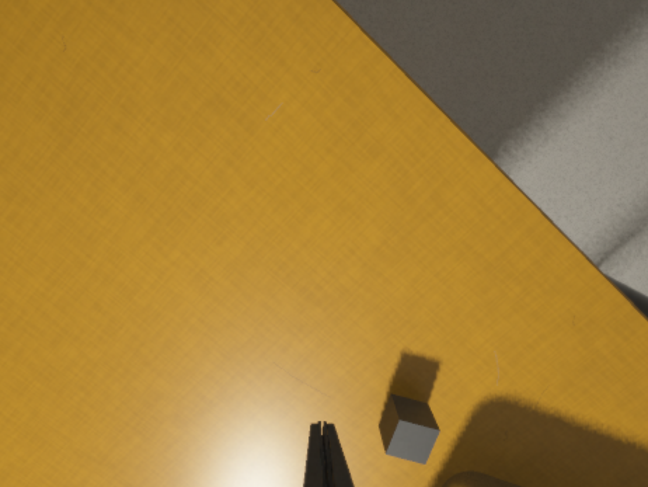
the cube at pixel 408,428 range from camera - 299 millimetres.
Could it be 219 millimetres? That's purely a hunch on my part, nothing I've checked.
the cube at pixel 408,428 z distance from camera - 299 millimetres.
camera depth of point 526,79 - 1149 millimetres.
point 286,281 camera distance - 295 millimetres.
